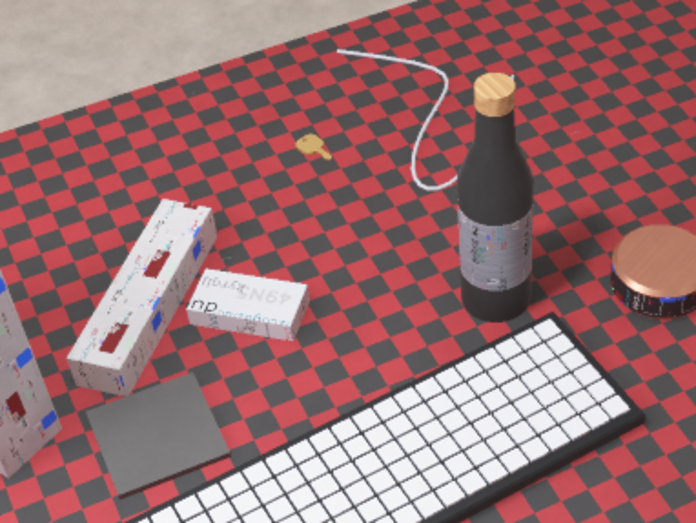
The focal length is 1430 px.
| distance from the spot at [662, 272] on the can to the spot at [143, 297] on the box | 43.1 centimetres |
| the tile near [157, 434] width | 8.9 centimetres |
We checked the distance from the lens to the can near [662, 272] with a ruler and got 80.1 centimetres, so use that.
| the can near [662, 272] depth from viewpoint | 80.1 centimetres |
